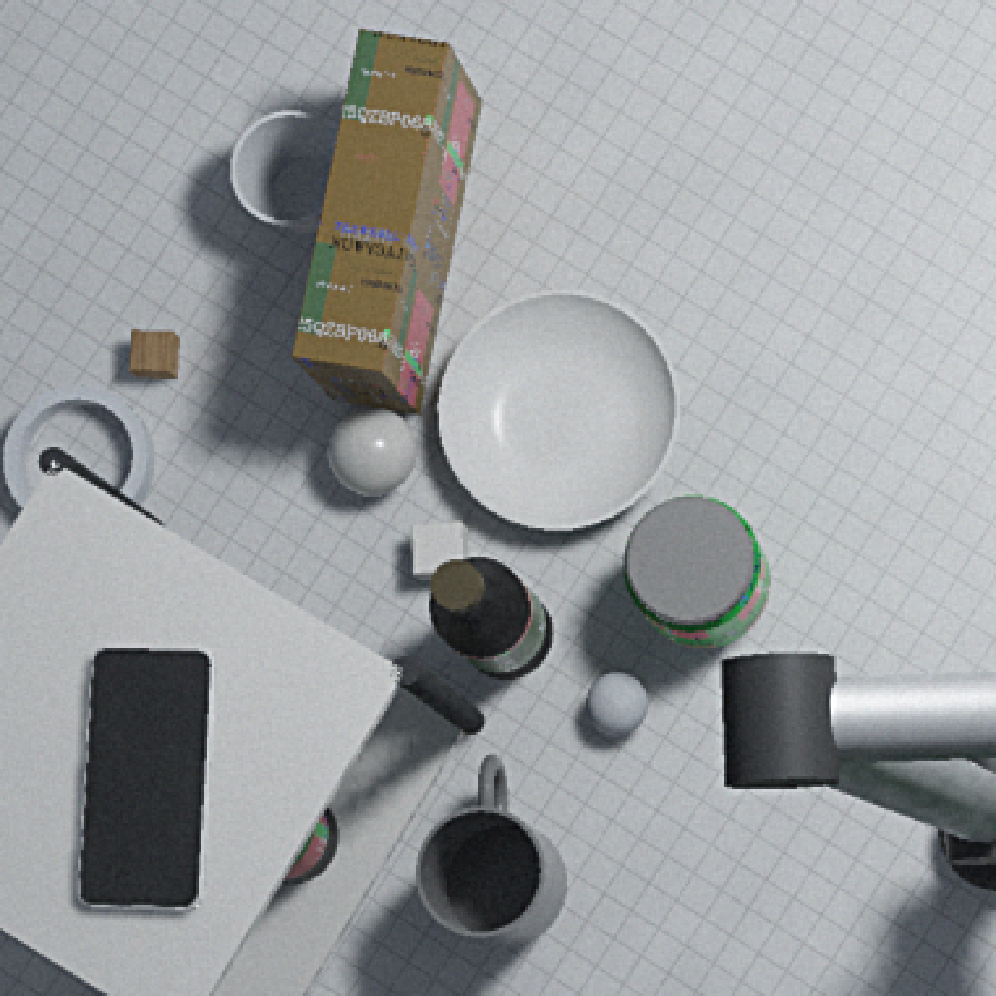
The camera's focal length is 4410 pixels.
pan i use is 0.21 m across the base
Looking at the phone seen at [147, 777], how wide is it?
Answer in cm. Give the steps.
Depth: about 254.7 cm
Opposite edges: (85, 774), (211, 781)
Span in the image = sqrt((211 - 85)^2 + (781 - 774)^2) = 126 px
Real span = depth * span in the image / focal length = 254.7 * 126 / 4410 = 7.3 cm
